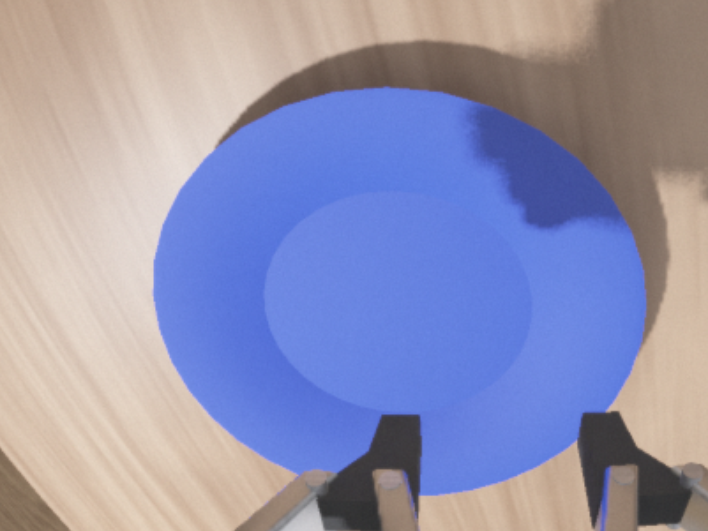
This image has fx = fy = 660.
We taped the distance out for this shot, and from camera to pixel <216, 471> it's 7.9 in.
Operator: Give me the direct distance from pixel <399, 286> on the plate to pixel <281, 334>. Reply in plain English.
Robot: I get 1.3 in.
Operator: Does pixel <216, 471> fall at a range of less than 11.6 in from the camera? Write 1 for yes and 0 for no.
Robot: 1
